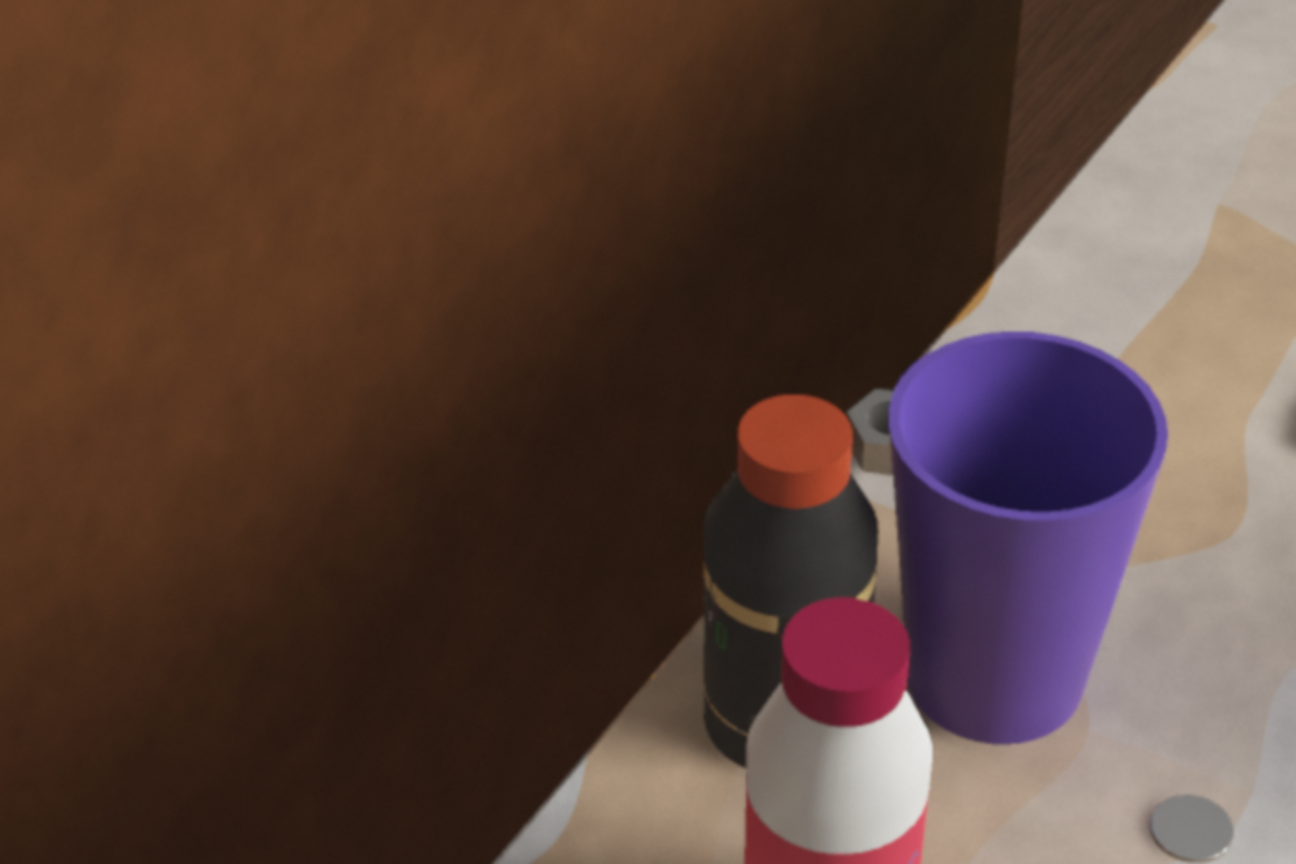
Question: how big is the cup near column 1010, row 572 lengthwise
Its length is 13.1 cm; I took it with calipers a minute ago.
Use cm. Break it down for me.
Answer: Real span = 13.1 cm (given)
Answer: 13.1 cm
